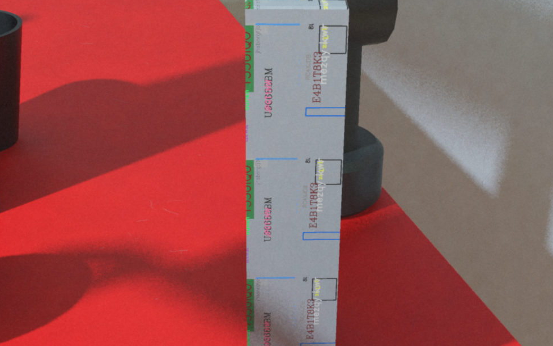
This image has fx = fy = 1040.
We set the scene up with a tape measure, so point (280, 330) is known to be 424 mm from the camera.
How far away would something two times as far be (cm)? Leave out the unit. 84.8
